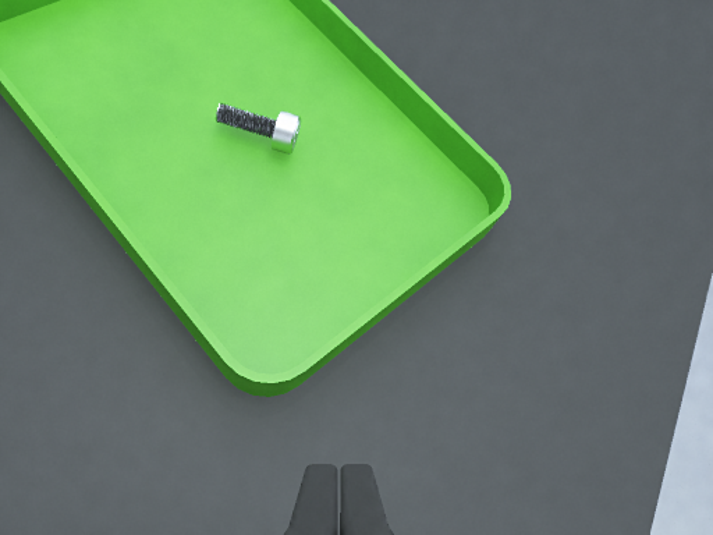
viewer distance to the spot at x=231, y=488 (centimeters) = 26.5
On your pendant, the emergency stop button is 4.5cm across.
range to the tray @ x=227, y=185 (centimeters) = 33
